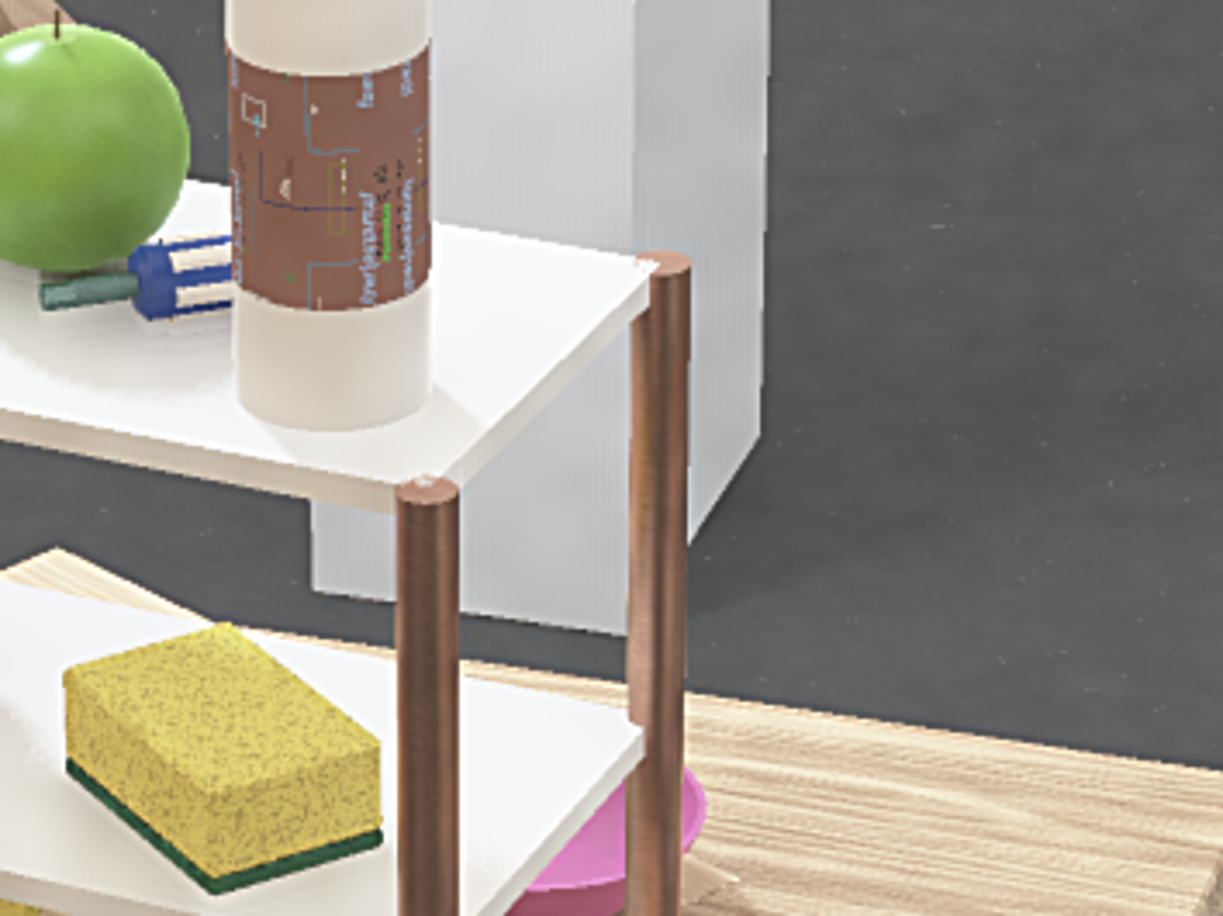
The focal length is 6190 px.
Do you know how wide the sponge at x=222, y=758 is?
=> 7 centimeters.
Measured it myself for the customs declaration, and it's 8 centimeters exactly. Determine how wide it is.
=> 8 centimeters.
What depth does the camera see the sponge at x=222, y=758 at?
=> 214 centimeters.
